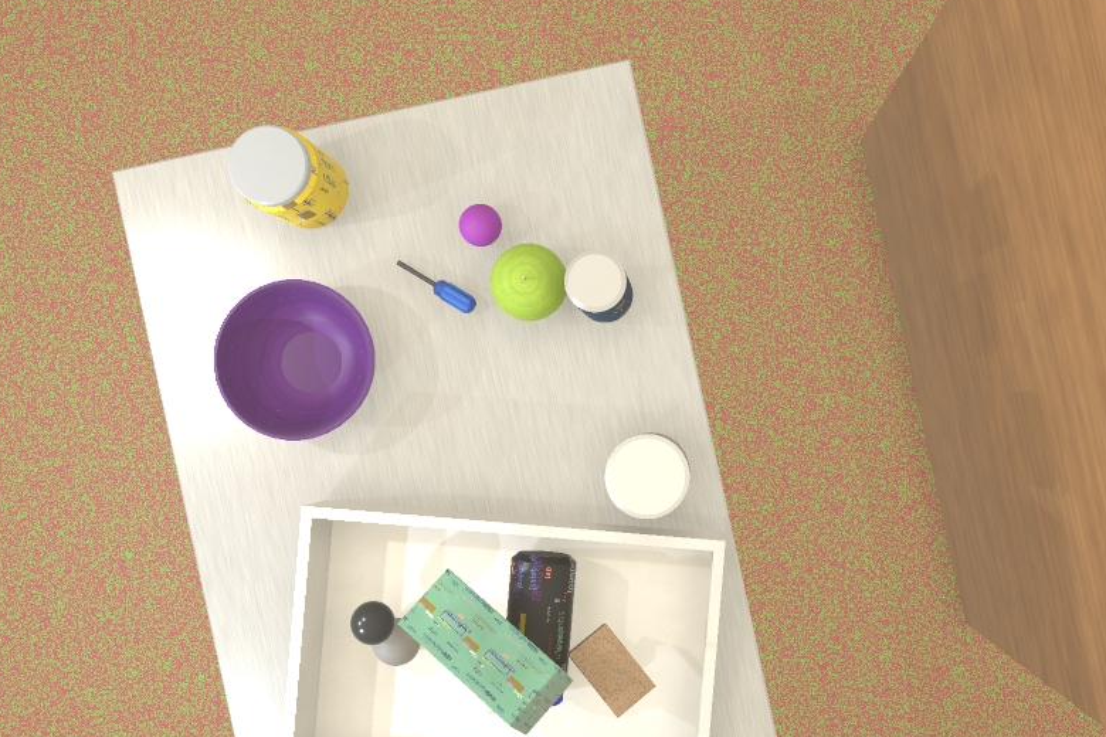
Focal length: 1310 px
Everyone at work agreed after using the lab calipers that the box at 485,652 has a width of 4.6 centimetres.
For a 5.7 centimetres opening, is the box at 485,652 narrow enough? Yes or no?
yes

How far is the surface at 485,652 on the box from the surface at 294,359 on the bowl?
26.8 centimetres

